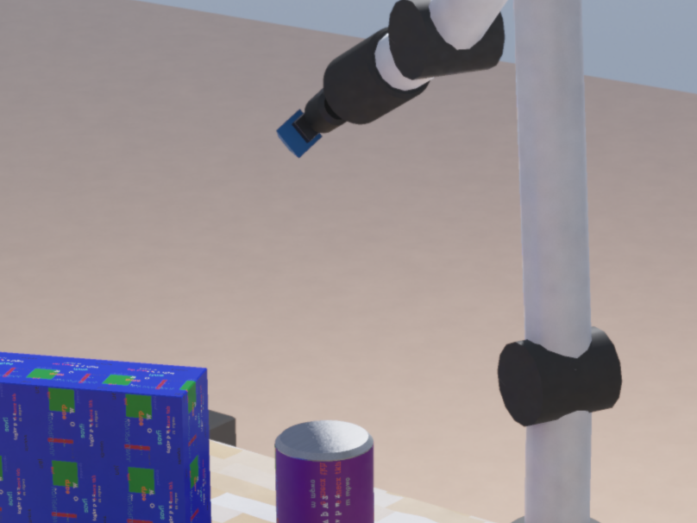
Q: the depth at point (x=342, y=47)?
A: 7.22 m
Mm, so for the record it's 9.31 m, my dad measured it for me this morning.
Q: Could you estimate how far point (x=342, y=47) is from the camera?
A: 9.31 m
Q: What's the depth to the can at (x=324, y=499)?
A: 2.51 m
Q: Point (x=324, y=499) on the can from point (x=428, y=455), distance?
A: 3.19 m
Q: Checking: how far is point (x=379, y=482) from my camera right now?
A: 5.55 m
